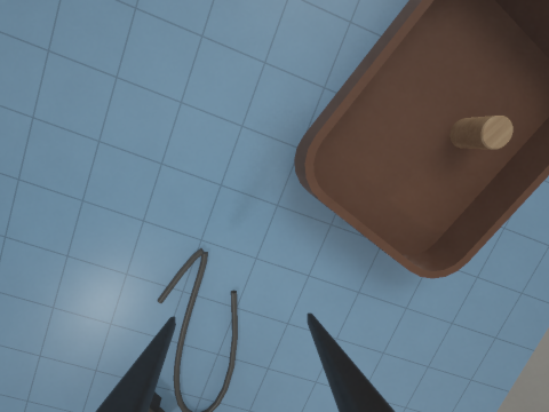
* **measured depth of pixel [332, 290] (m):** 0.243
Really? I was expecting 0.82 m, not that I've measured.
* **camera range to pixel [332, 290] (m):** 0.243
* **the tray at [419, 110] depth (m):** 0.219
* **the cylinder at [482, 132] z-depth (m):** 0.198
